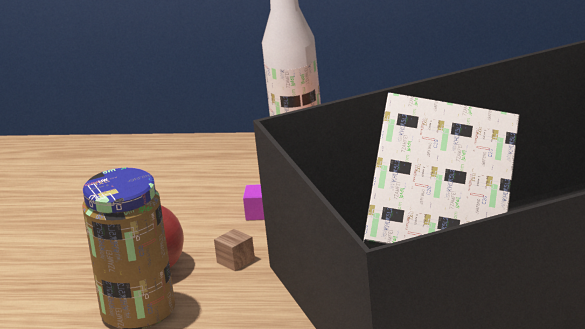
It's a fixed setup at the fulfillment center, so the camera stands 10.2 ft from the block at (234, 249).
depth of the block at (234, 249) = 10.2 ft.
